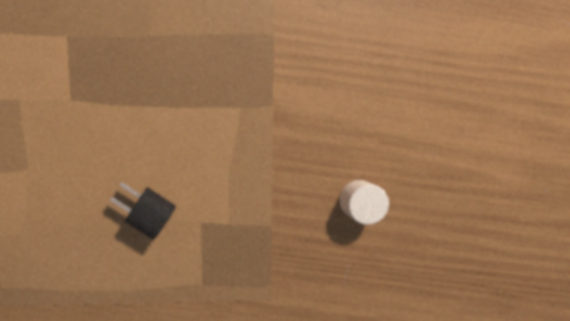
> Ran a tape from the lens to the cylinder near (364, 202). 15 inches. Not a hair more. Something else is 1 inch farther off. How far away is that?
16 inches.
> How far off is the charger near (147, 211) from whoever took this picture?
13.9 inches.
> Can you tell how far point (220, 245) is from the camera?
15.3 inches.
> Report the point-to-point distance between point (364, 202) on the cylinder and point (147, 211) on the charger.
6 inches.
